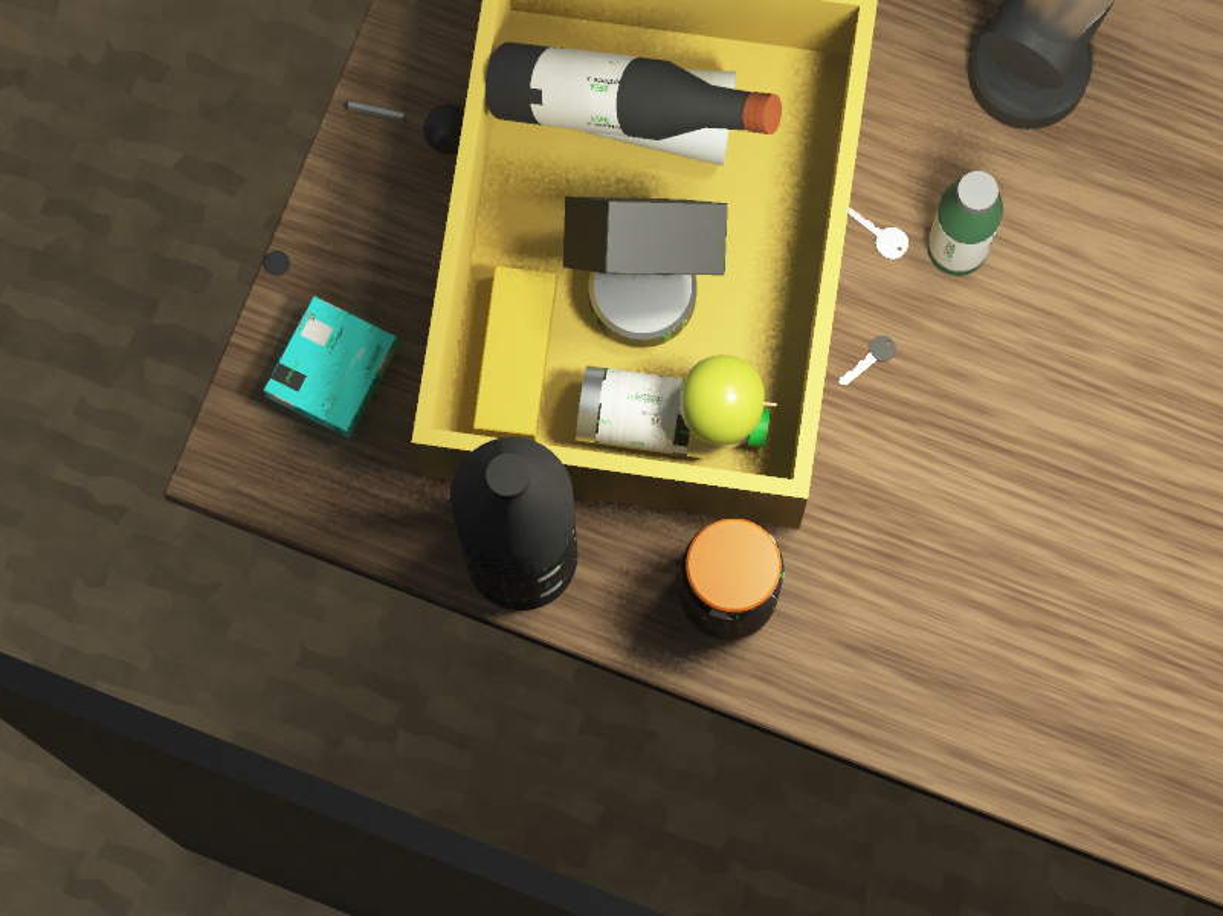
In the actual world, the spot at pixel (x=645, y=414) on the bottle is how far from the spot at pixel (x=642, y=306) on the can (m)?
0.09 m.
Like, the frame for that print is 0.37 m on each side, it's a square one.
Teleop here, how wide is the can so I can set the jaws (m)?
0.08 m.
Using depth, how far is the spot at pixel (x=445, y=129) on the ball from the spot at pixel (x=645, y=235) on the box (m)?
0.22 m.
